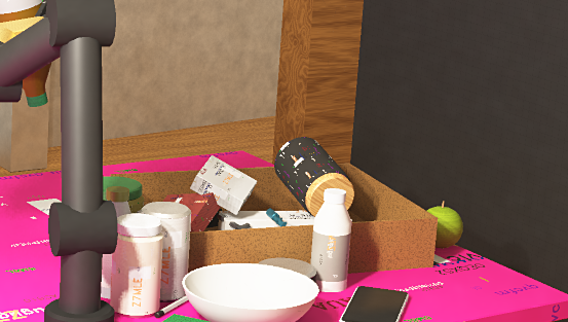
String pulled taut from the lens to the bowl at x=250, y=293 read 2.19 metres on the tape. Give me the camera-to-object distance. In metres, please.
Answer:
The camera is 2.19 metres from the bowl at x=250, y=293.
